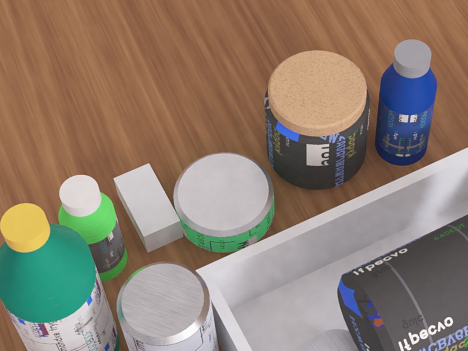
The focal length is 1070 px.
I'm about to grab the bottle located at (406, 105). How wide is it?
Around 0.046 m, I'd say.
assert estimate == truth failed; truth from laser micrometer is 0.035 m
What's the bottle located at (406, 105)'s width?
According to the information above, 0.035 m.
